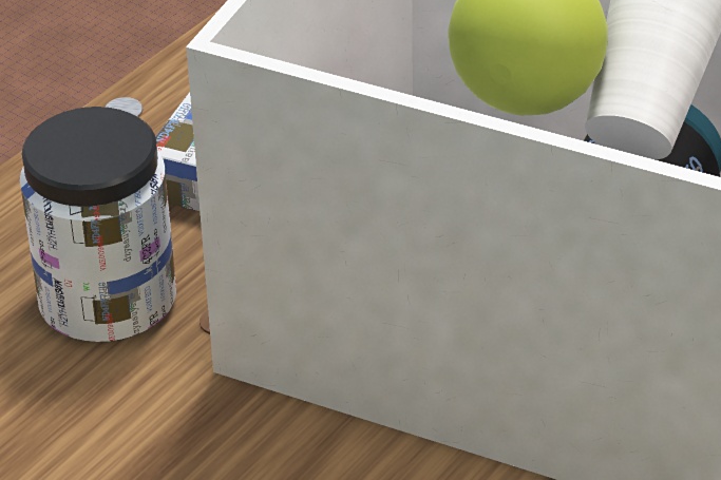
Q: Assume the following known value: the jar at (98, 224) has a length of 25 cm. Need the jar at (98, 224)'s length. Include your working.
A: Real size ≈ 25.0 cm, as given
Answer: 25.0 cm
